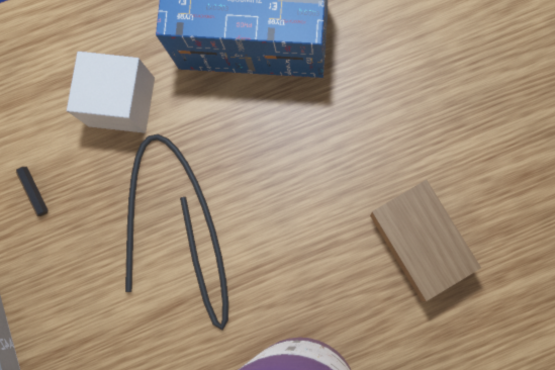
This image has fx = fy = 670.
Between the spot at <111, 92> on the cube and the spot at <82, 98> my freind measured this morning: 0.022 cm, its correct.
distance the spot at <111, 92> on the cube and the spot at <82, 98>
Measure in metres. I think there's been a mix-up: it looks like 0.022 meters, not 0.022 cm.
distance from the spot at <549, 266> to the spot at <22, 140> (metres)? Just about 0.432 meters.
